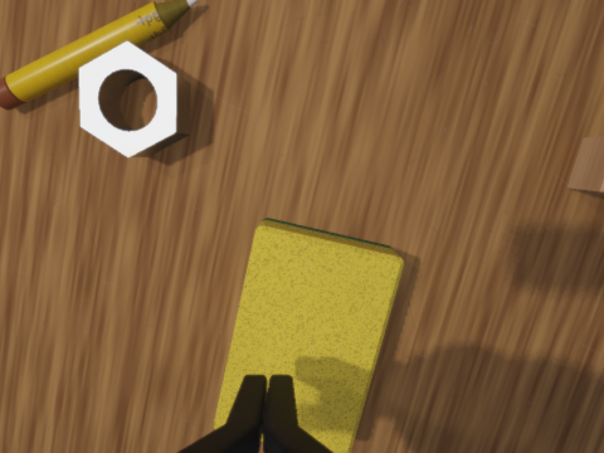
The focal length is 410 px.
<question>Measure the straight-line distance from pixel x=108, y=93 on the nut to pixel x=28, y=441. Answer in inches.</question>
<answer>7.2 inches.</answer>
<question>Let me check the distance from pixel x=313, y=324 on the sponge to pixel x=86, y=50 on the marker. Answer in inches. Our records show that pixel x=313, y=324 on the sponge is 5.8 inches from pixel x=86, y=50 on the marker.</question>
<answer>5.8 inches.</answer>
